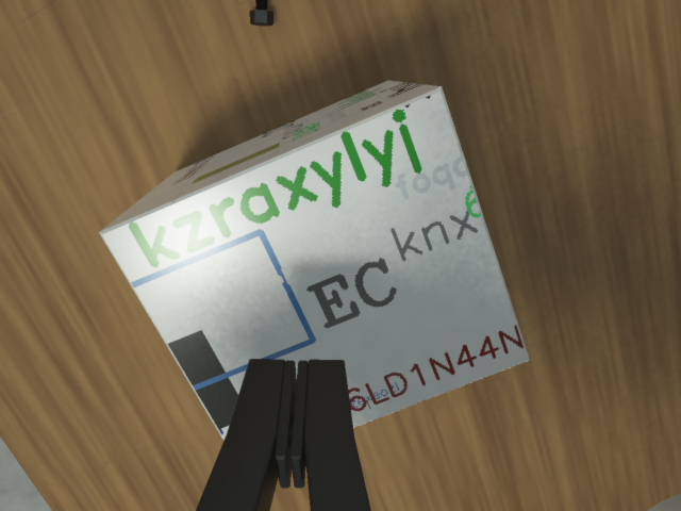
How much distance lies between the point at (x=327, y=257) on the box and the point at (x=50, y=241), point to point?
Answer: 14.8 centimeters
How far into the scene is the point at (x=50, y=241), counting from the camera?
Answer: 22.8 centimeters
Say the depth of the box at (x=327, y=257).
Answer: 14.5 centimeters
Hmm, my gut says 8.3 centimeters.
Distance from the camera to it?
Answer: 14.5 centimeters
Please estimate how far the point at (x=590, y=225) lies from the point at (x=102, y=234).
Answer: 20.6 centimeters
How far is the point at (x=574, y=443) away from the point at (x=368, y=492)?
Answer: 11.4 centimeters
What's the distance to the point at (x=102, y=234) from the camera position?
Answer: 13.9 centimeters
